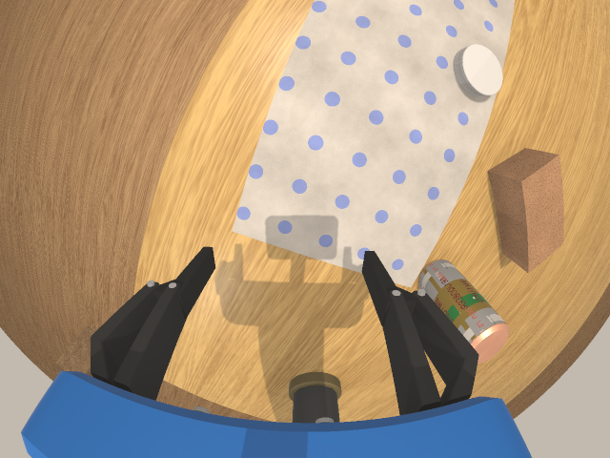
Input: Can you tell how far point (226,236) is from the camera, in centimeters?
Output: 27.4 cm.
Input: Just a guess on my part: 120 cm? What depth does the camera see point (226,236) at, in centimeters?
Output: 27.4 cm.
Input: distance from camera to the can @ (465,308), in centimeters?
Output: 19.8 cm.
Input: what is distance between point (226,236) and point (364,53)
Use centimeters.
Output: 24.5 cm.
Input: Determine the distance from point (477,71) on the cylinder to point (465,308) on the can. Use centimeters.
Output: 24.4 cm.
